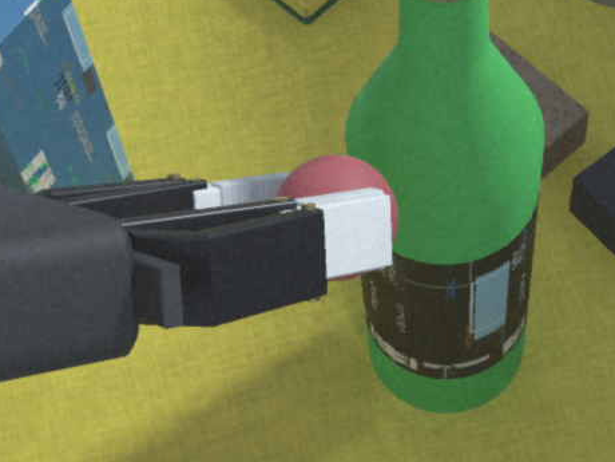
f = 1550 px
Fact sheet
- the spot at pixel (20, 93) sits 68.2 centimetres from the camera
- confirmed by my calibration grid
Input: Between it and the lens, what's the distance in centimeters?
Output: 68.2 cm
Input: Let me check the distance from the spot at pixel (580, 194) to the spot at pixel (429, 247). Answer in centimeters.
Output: ~18.9 cm
